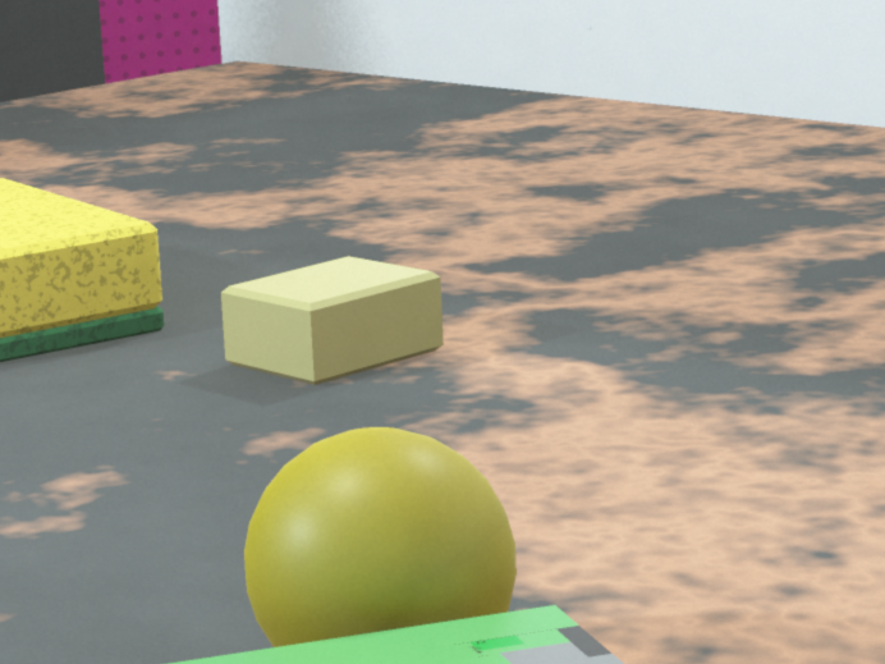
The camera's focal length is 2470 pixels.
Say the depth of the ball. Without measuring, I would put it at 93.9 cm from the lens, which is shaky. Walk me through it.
Physical span ~ 4.0 cm
Opposite edges: (244, 549), (503, 509)
Span in the image = sqrt((503 - 244)**2 + (549 - 509)**2) = 262 px
Distance = focal length * physical span / span in the image = 2470 * 4.0 / 262 = 37.7 cm
